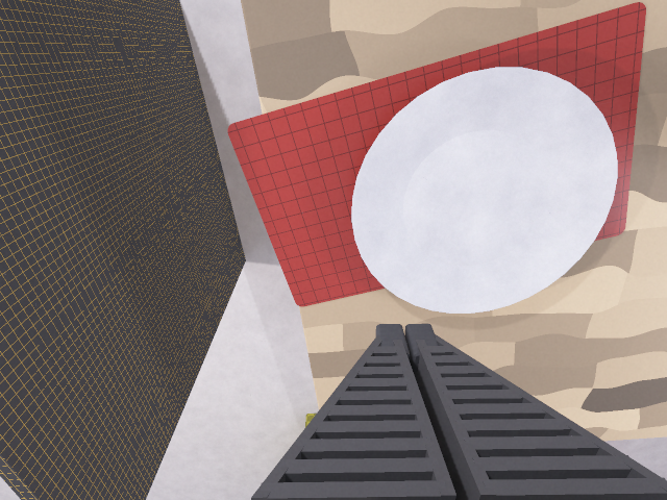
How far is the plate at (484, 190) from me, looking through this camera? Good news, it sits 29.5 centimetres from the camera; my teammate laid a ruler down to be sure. 29.5 centimetres
